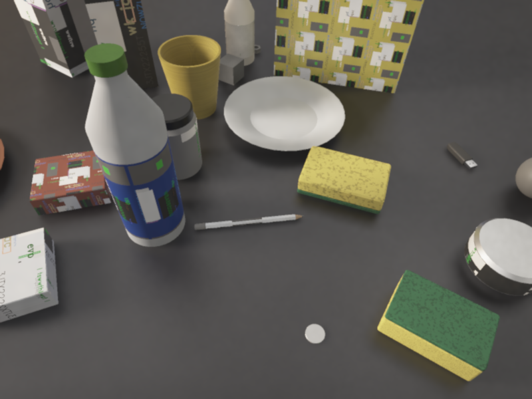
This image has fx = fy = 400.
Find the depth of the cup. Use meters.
0.548
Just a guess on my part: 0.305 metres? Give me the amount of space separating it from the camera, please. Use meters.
0.548
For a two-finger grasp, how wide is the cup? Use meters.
0.075
